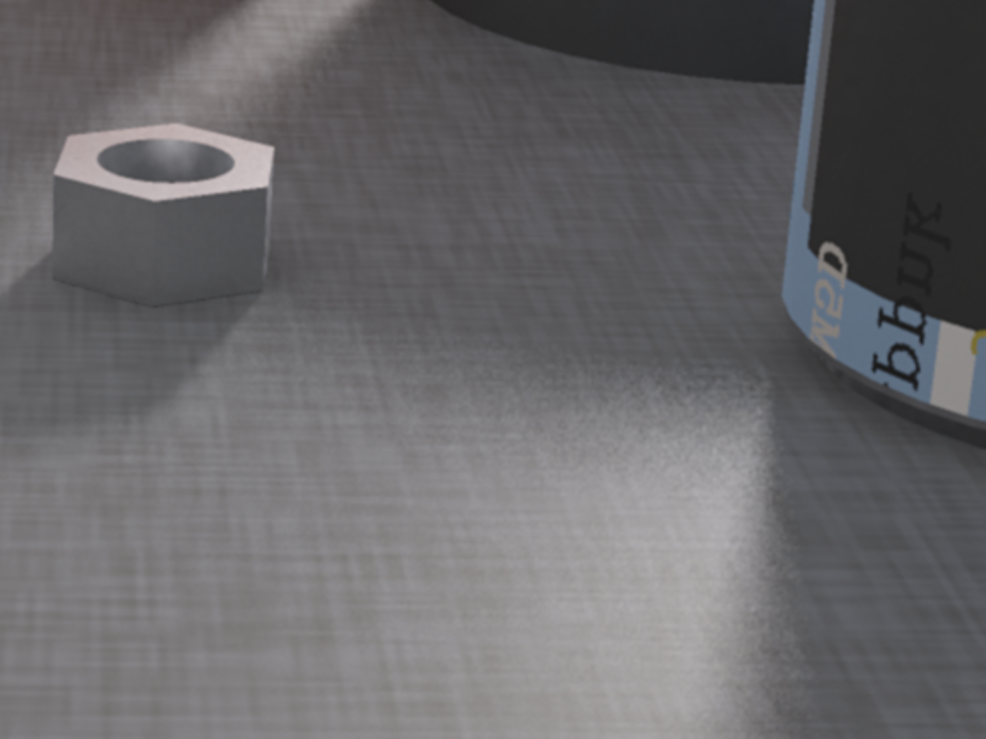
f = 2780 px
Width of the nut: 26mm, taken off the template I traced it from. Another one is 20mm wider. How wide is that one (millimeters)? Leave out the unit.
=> 46
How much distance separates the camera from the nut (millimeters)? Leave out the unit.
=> 328
